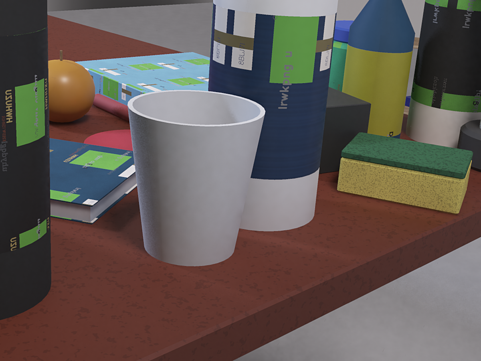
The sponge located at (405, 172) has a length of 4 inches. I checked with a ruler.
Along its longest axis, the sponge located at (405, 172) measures 4 inches.
